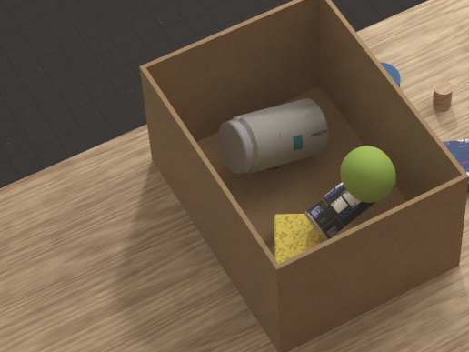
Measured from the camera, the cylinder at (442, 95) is 2.67 metres away.
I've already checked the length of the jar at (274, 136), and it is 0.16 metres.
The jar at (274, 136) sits 2.46 metres from the camera.
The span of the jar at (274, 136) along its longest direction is 0.16 metres.
